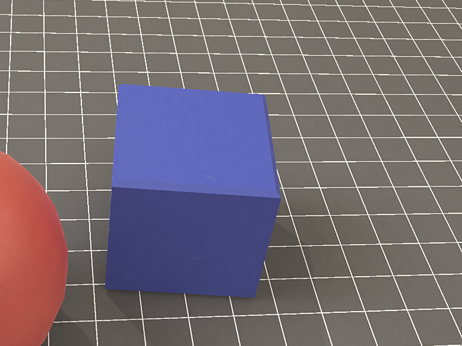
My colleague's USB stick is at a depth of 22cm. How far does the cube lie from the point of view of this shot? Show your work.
True span ~ 4.3 cm
Opposite edges: (112, 186), (280, 197)
Span in pixels = sqrt((280 - 112)**2 + (197 - 186)**2) = 168 px
Focal length ~ 820 px
Depth = focal length * true span / span in pixels = 820 * 4.3 / 168 = 21.0 cm
